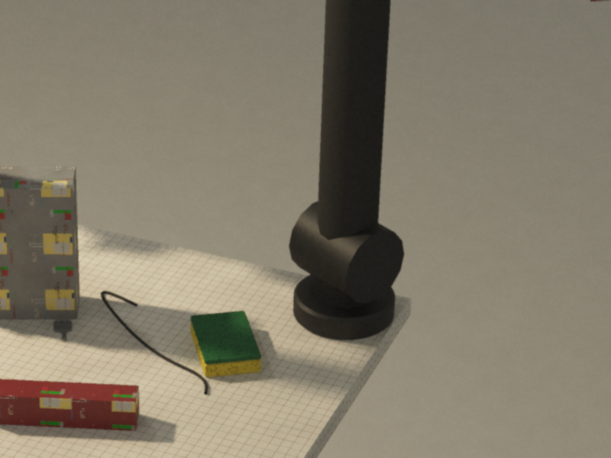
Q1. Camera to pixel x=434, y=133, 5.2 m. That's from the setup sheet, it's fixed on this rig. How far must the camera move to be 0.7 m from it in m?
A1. 4.5 m

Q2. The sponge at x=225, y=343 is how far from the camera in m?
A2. 2.61 m

